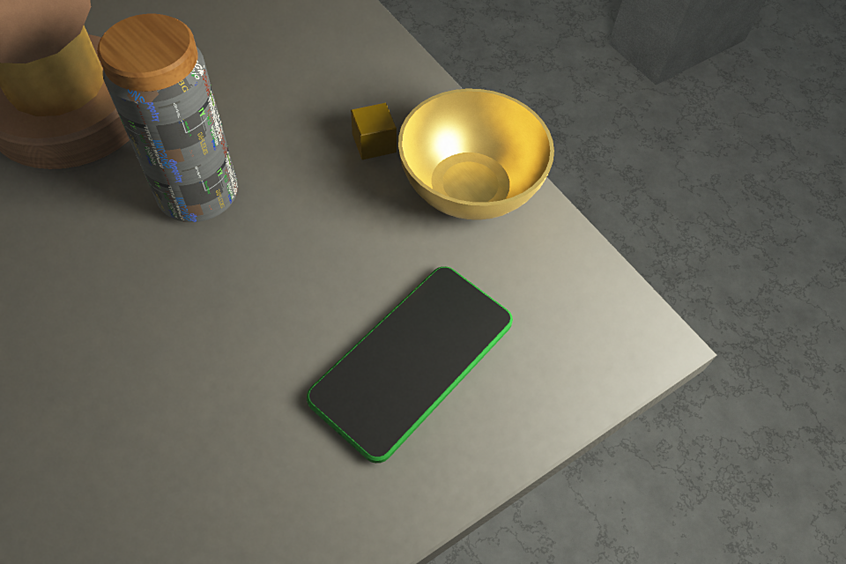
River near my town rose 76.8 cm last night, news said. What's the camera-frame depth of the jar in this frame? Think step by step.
Actual size ≈ 6.2 cm
Opposite edges: (127, 136), (213, 98)
Size in pixels = √((213 - 127)² + (136 - 98)²) = 94 px
Focal length ≈ 730 px
Distance = focal length × actual size / size in pixels = 730 × 6.2 / 94 = 48.1 cm
